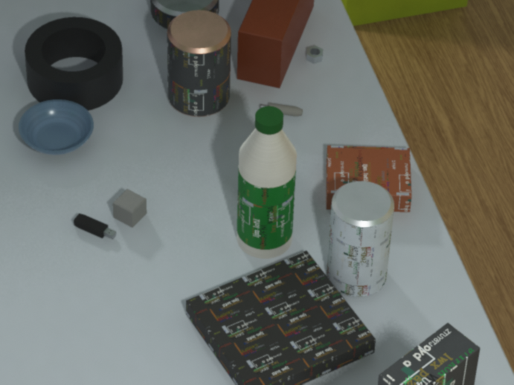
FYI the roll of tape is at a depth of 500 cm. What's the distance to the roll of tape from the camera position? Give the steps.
Distance: about 500.0 cm (your figure)
Answer: 500.0 cm
